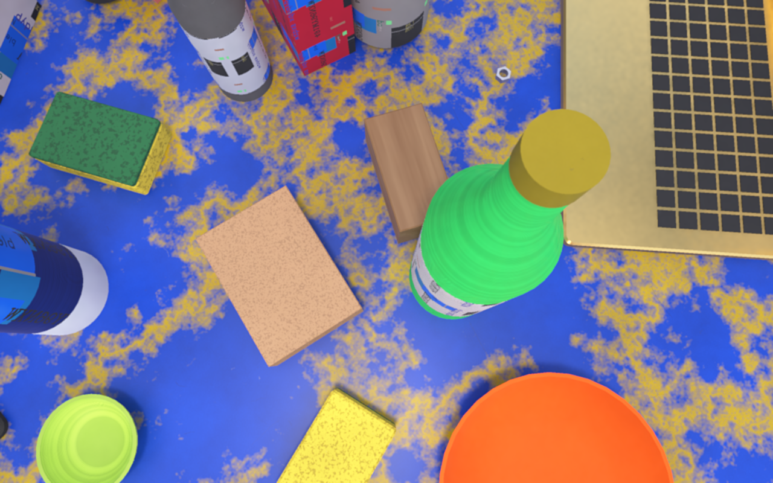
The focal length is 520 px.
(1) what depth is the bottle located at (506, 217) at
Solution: 215 mm
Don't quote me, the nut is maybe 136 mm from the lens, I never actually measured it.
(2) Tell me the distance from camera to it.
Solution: 506 mm
